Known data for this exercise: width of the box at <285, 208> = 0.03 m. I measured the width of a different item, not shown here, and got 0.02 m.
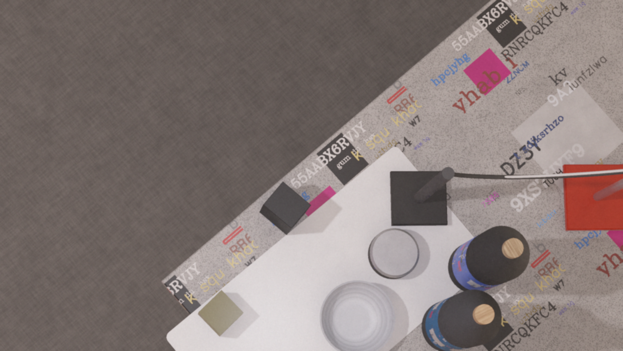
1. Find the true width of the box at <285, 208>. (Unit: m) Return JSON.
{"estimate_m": 0.03}
